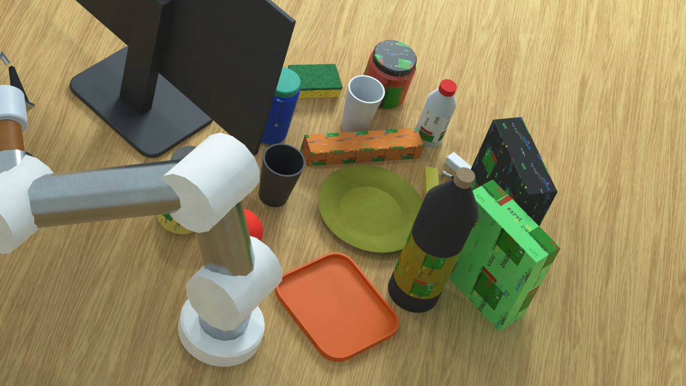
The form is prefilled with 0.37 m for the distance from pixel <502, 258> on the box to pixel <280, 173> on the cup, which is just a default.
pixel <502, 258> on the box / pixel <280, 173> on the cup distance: 0.42 m
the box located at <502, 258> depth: 2.58 m
